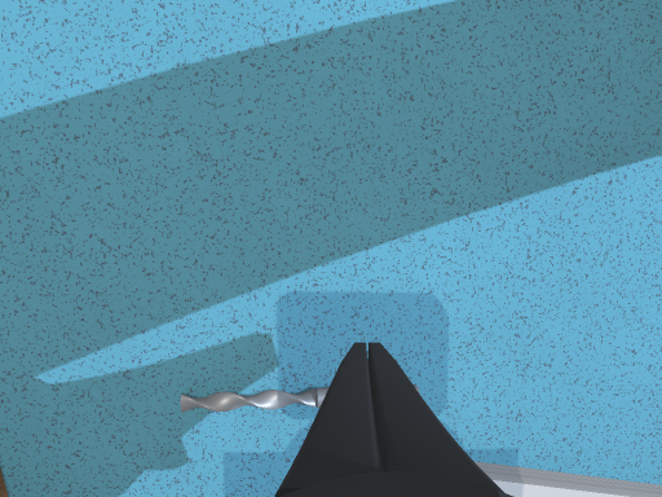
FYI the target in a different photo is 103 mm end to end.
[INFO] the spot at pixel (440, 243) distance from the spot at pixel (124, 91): 125 mm.
